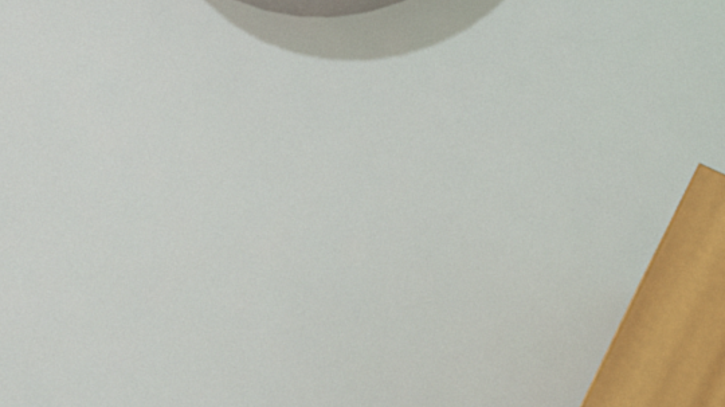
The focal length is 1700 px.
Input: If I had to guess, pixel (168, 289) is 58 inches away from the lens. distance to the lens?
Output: 9 inches
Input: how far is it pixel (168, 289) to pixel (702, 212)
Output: 3.2 inches
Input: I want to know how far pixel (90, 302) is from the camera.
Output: 9 inches
